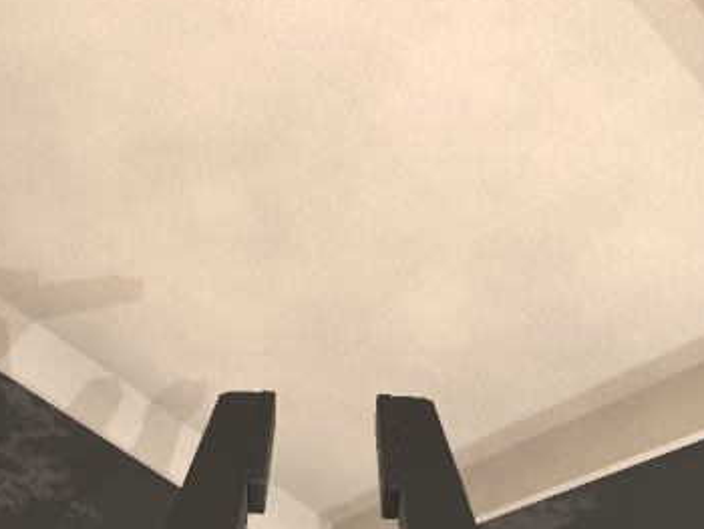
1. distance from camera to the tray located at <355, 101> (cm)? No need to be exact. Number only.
13
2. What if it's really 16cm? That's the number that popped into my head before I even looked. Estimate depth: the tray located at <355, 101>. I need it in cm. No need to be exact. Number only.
13
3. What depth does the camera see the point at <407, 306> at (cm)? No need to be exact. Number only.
16
